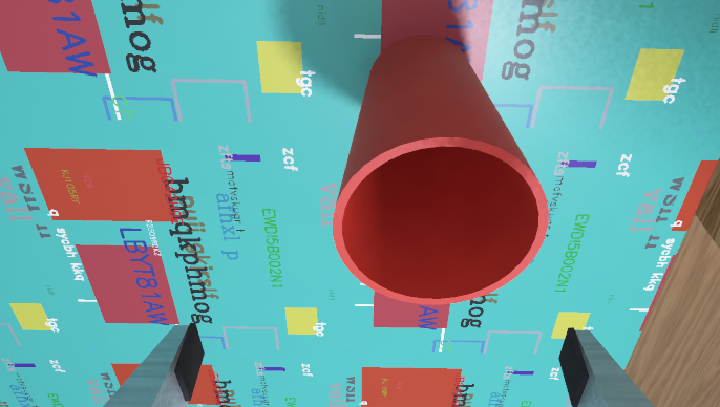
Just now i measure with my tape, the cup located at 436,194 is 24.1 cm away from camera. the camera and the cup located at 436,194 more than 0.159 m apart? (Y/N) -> Y
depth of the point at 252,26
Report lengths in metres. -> Approximately 0.253 m
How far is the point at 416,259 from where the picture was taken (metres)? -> Approximately 0.215 m
